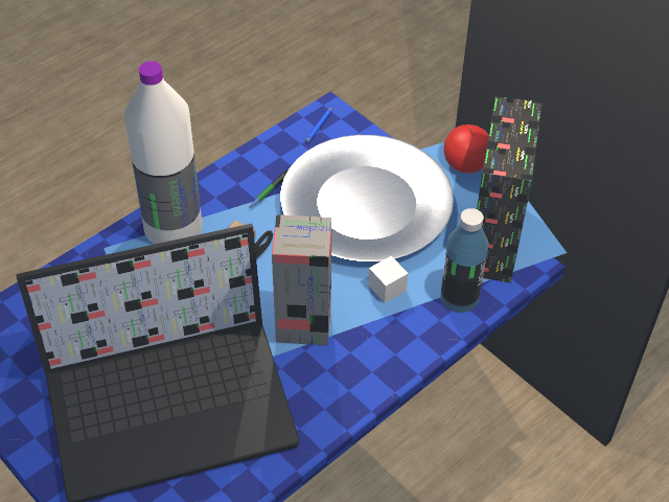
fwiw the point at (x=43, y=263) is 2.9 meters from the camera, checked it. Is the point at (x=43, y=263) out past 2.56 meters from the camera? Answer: yep
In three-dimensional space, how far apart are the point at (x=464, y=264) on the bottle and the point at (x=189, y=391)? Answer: approx. 0.41 meters
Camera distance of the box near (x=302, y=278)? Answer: approx. 1.5 meters
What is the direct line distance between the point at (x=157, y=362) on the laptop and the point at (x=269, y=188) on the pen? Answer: approx. 0.36 meters
